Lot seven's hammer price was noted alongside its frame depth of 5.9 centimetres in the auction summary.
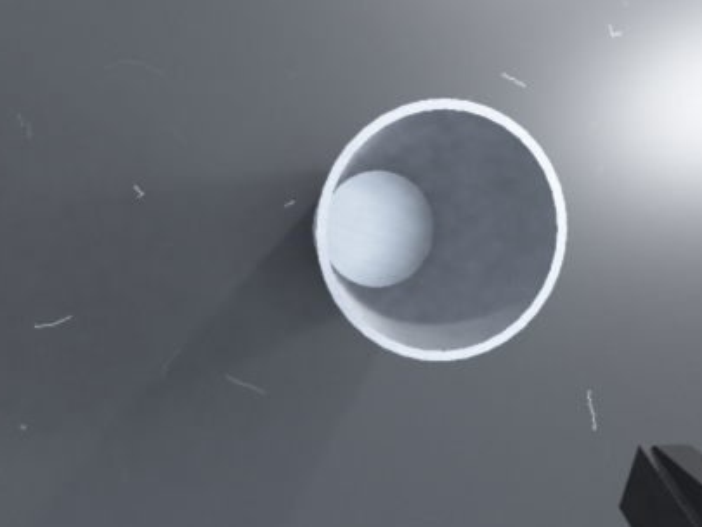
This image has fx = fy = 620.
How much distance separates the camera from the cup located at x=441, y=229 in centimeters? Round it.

28

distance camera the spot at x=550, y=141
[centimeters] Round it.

30

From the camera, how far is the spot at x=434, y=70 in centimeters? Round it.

29

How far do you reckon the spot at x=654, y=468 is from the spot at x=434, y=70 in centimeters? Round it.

23

